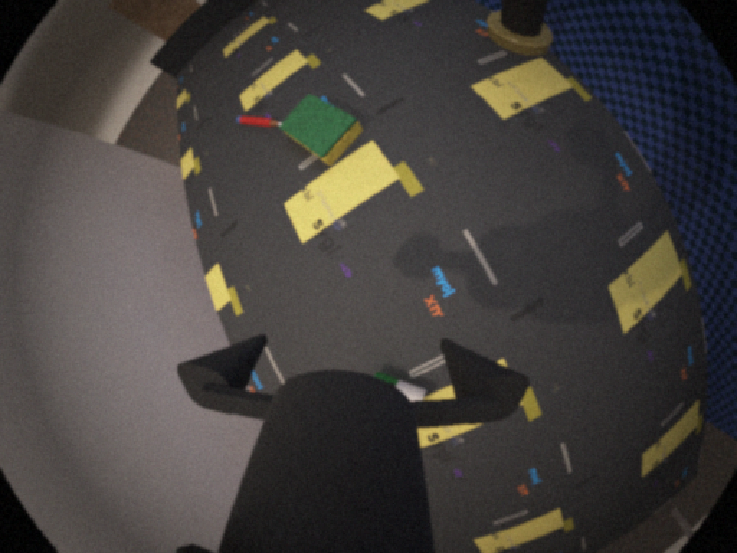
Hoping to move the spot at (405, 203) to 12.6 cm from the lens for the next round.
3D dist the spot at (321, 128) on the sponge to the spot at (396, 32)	20.3 cm
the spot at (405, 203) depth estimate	23.9 cm
